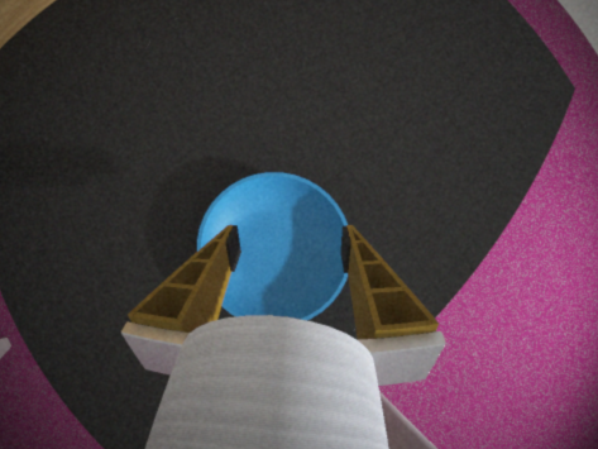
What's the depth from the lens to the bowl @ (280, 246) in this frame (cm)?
about 22.4 cm
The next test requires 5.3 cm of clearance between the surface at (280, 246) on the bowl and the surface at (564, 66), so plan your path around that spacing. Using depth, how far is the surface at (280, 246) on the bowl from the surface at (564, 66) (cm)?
about 277.7 cm
